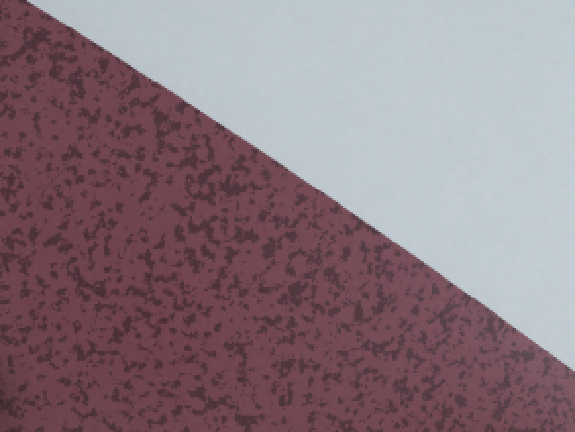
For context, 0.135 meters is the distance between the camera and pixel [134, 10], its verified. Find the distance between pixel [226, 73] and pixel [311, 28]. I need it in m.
Around 0.016 meters
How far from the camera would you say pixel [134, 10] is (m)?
0.135 meters
